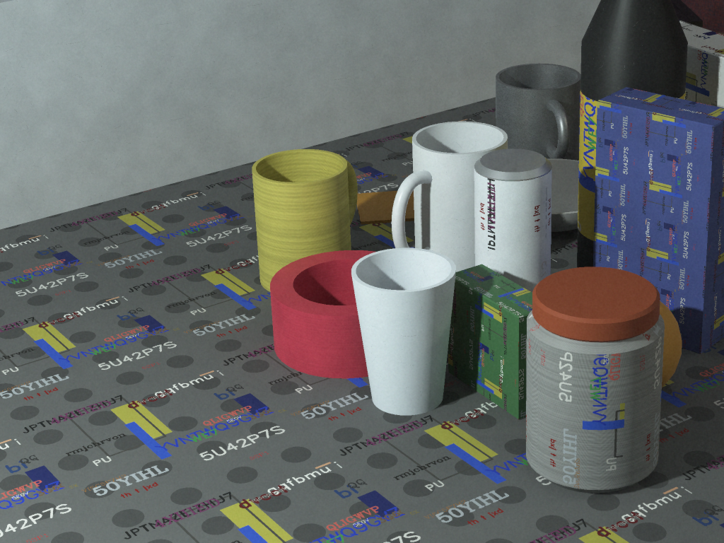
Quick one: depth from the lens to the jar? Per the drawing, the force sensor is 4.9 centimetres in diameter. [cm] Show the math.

Real size ~ 7.9 cm
Opposite edges: (526, 378), (661, 380)
Apparent size = sqrt((661 - 526)**2 + (380 - 378)**2) = 135 px
Focal length ~ 1570 px
Distance = focal length * real size / apparent size = 1570 * 7.9 / 135 = 91.9 cm
